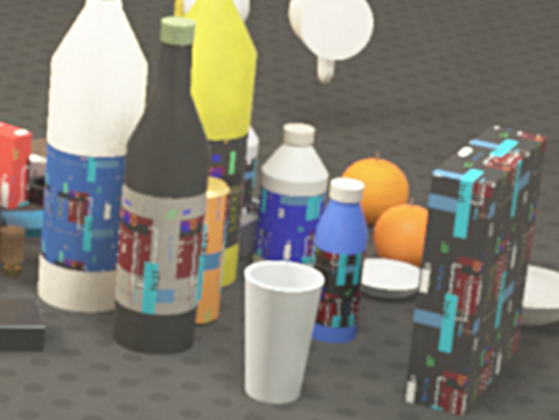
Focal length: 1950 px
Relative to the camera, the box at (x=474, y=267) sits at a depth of 1.66 m.
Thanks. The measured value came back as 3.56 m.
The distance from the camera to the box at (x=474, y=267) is 3.56 m.
